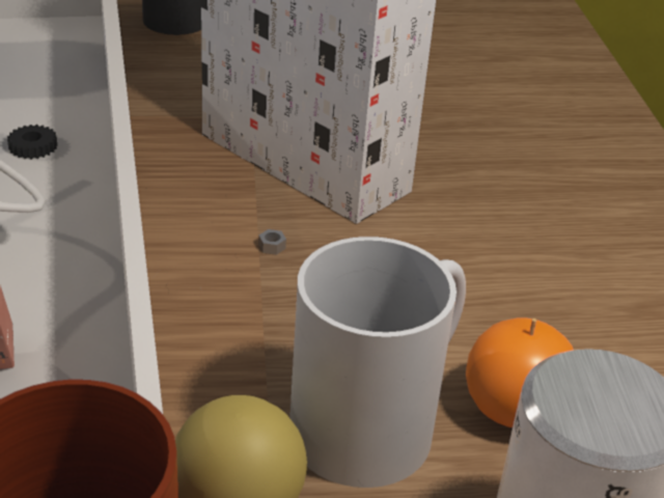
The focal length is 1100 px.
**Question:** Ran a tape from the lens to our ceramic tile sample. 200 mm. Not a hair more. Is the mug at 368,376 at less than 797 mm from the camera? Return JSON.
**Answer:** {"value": true}

